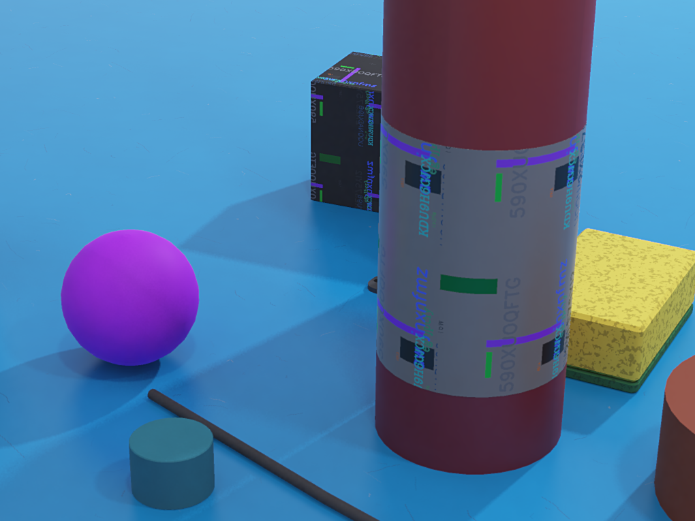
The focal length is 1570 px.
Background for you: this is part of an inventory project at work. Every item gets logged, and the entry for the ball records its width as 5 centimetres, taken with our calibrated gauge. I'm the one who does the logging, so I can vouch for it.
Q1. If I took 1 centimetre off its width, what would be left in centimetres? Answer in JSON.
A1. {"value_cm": 4}

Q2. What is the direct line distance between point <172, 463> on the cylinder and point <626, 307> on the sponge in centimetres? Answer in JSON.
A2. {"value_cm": 19}

